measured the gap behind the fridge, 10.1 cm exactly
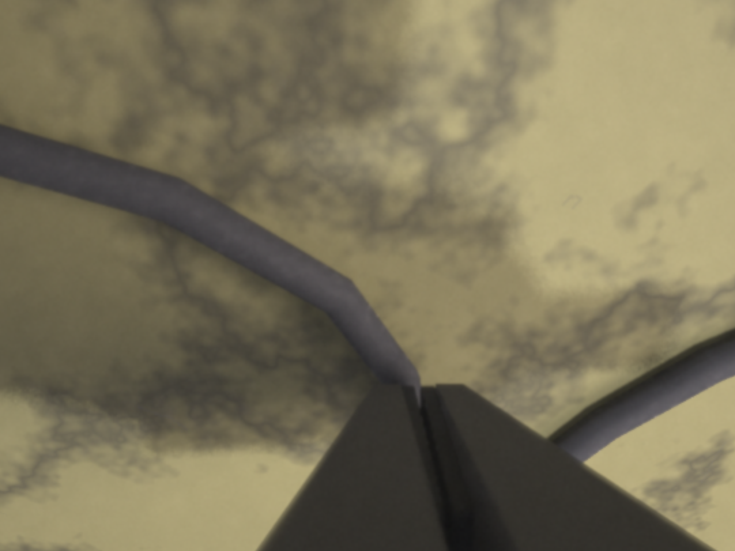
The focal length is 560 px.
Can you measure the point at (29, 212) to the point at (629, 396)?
11 cm

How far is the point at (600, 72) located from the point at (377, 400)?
5.7 cm

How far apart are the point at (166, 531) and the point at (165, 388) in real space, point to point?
4.5 cm

